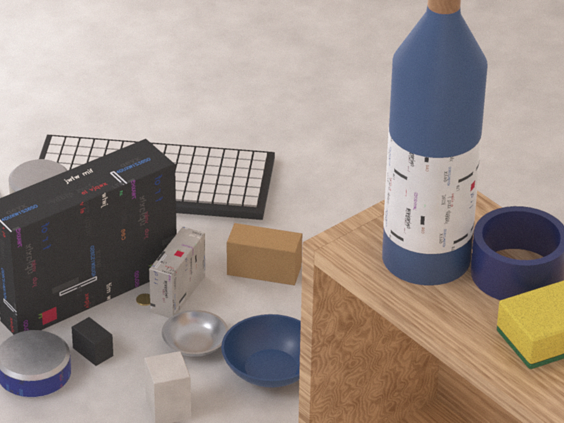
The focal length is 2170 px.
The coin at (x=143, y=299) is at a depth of 2.6 m.
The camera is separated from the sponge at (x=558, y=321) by 2.02 m.
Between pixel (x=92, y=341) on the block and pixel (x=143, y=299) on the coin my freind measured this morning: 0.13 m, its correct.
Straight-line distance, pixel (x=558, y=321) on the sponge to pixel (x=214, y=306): 0.67 m.
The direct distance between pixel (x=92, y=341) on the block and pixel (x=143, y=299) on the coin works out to 0.13 m.
